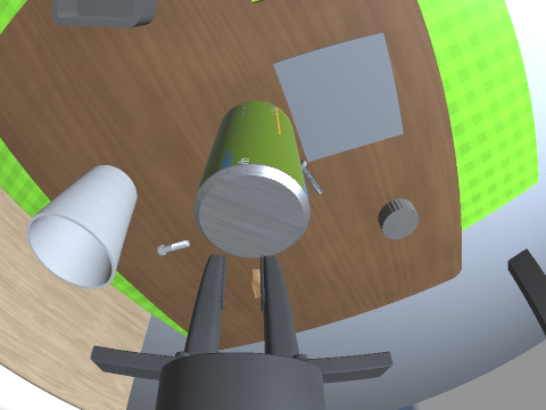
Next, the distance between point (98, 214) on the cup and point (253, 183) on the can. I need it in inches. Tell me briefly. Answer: Straight line: 5.7 inches.
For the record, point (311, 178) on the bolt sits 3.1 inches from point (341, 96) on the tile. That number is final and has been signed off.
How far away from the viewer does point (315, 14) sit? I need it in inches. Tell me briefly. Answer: It's 7.8 inches away.
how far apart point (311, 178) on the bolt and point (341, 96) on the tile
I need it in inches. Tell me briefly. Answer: 3.1 inches
